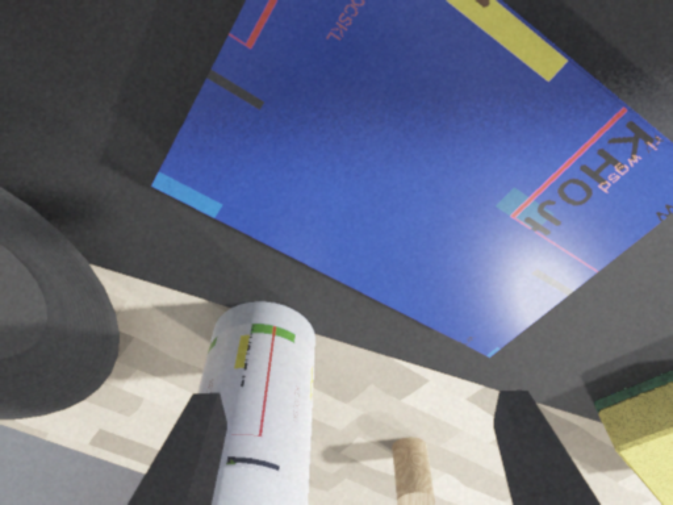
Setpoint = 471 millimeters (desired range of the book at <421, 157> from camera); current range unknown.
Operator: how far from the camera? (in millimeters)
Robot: 185 millimeters
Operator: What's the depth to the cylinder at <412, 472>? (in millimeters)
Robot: 313 millimeters
